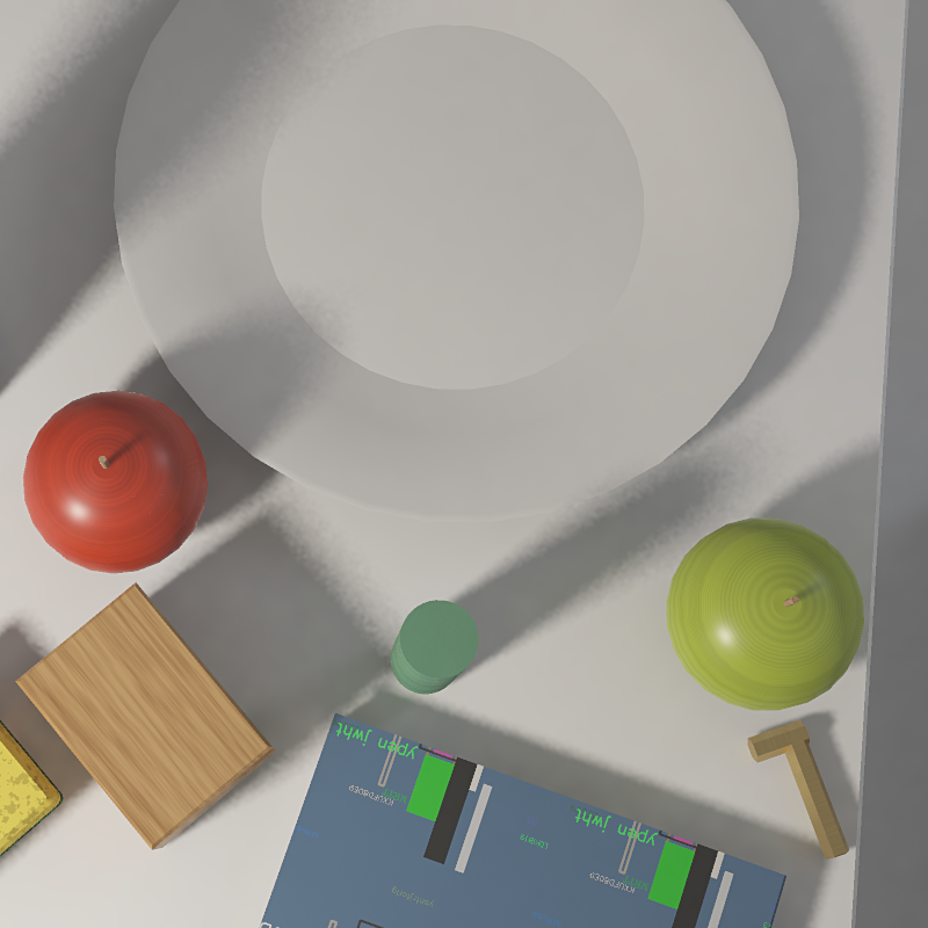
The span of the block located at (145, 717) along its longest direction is 0.075m.
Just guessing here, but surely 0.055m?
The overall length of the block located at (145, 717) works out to 0.075m.
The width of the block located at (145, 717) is 0.053m.
